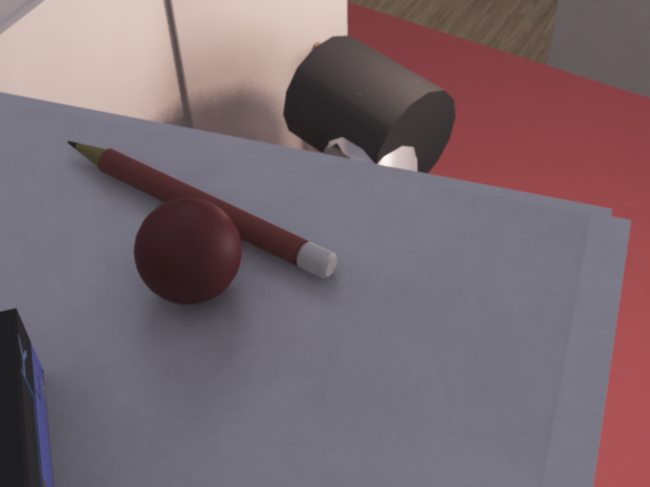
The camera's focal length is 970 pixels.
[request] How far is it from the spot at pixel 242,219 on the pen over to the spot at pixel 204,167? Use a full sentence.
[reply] The direct distance between the spot at pixel 242,219 on the pen and the spot at pixel 204,167 works out to 3.3 cm.
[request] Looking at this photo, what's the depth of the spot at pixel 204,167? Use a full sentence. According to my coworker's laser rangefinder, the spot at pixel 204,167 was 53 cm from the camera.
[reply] Relative to the camera, the spot at pixel 204,167 sits at a depth of 53 cm.
